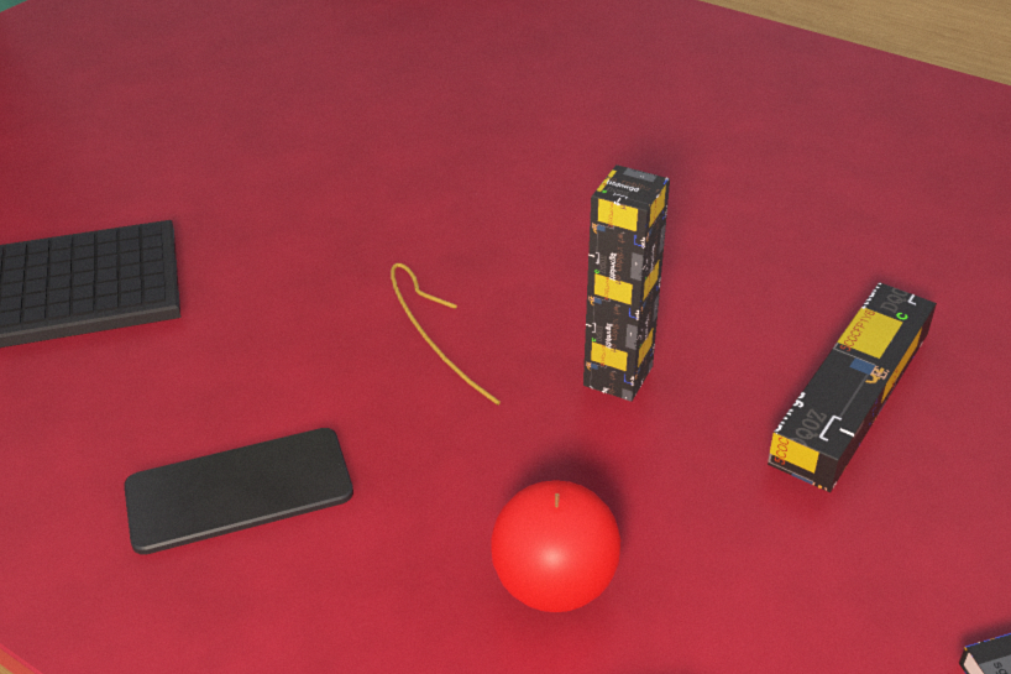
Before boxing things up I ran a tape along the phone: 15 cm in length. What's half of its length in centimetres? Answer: That would be 7.5 cm.
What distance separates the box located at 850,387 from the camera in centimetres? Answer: Depth: 87.6 cm.
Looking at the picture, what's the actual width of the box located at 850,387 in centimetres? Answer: 5.4 cm
